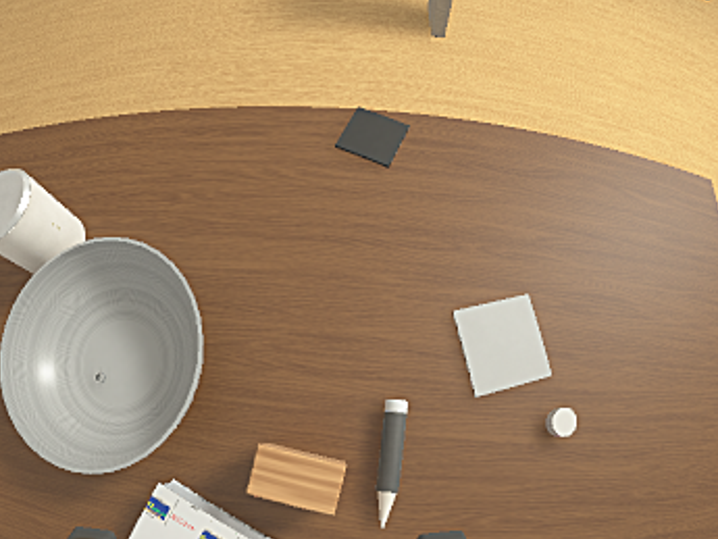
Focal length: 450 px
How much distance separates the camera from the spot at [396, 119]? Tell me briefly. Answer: Close to 0.467 metres.
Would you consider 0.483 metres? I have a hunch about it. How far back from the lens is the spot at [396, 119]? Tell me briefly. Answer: 0.467 metres, roughly.
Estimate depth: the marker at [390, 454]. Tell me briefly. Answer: Approximately 0.332 metres.
